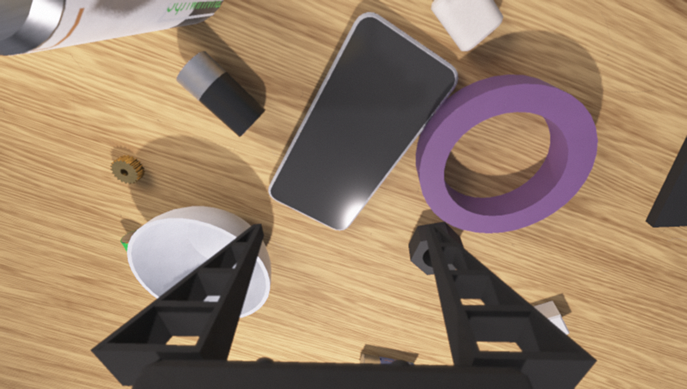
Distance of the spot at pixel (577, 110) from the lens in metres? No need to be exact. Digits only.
0.18
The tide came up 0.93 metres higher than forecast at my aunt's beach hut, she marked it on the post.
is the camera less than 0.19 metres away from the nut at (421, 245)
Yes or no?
no
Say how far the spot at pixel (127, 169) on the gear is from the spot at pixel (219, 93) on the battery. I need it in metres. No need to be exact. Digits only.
0.12
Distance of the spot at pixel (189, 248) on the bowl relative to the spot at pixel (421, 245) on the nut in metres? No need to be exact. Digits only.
0.21
